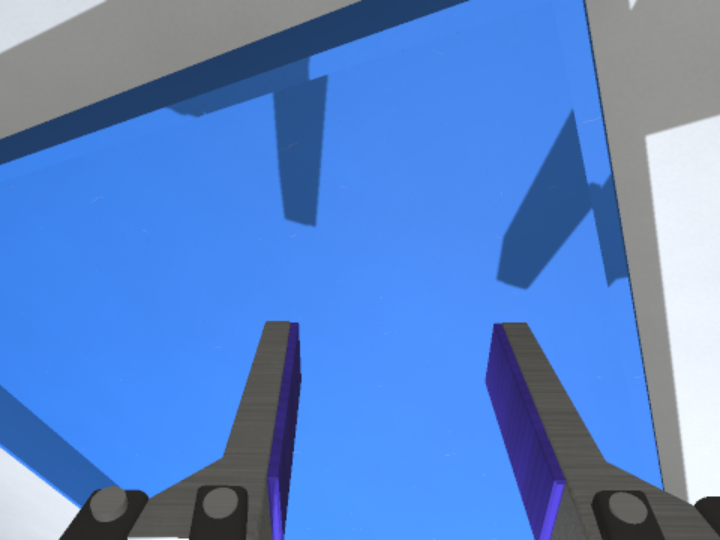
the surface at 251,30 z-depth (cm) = 10.8
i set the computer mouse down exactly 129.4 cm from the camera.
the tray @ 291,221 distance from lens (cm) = 13.4
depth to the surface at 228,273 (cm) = 15.3
